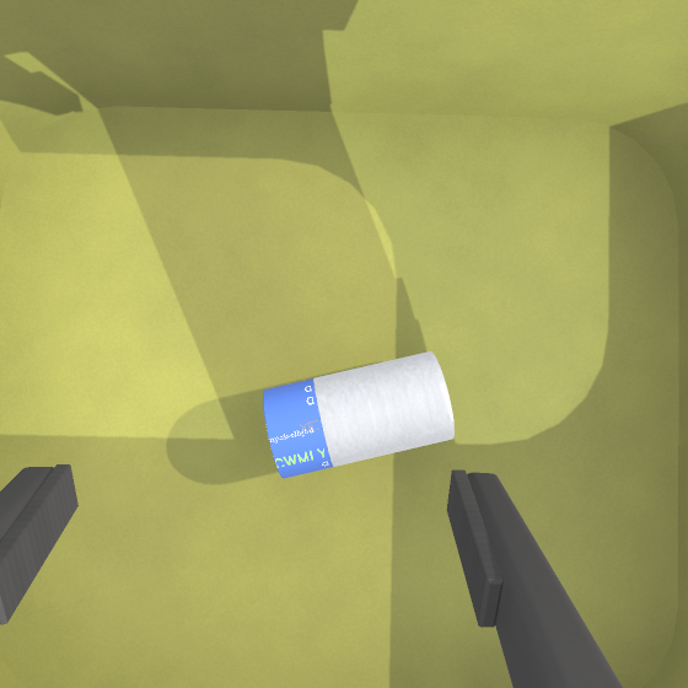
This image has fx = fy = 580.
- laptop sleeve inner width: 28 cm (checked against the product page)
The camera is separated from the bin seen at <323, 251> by 18 cm.
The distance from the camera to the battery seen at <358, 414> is 16 cm.
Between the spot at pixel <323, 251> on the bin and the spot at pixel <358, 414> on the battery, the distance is 6 cm.
